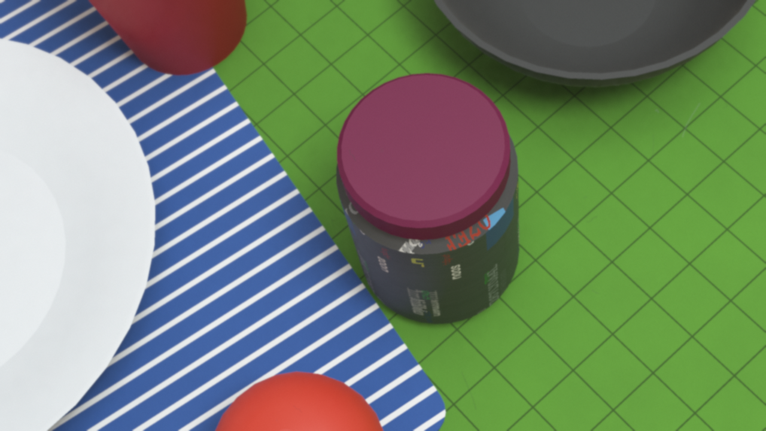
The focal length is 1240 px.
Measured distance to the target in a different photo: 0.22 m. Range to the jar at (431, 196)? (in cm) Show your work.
Physical size ≈ 6.8 cm
Edge pixels: (340, 199), (518, 197)
Size in the image = √((518 − 340)² + (199 − 197)²) = 178 px
Distance = focal length × physical size / size in the image = 1240 × 6.8 / 178 = 47.4 cm
